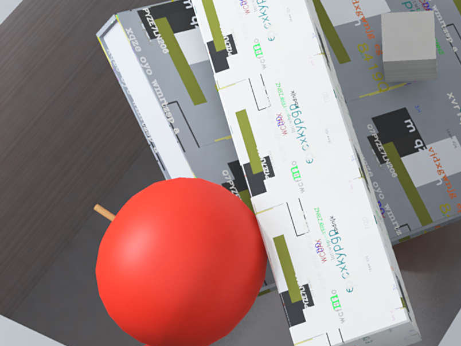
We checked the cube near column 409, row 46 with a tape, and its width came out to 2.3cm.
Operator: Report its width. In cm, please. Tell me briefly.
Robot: I'll go with the given 2.3cm.
